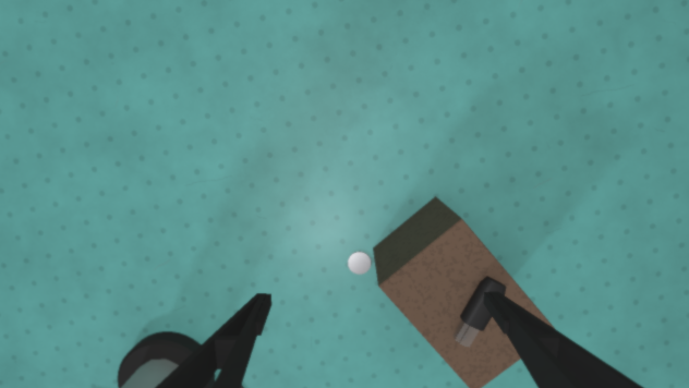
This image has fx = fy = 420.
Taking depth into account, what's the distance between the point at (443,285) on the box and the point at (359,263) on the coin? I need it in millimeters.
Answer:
113
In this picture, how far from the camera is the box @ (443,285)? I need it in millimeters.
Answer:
294
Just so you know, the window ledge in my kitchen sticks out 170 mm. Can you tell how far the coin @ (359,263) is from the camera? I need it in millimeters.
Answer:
393
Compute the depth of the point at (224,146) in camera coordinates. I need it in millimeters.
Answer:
381
